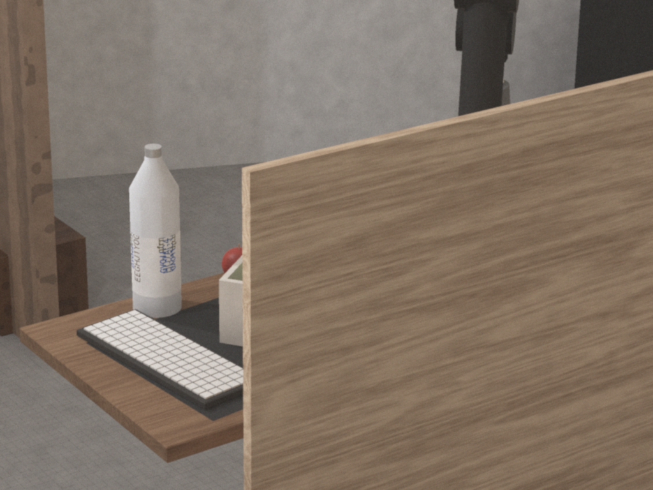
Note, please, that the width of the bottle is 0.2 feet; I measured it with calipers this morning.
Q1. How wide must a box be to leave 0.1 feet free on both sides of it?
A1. 0.4 feet

